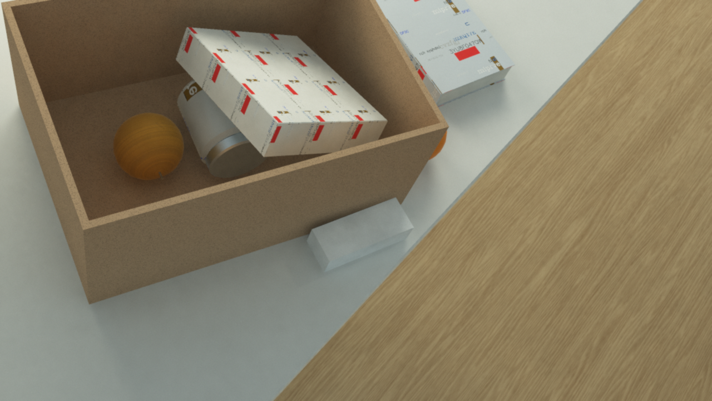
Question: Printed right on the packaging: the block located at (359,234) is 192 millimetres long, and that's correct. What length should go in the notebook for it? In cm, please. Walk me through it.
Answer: Physical size ≈ 19.2 cm (given)
There's nothing to calculate: the length is 19.2 cm.
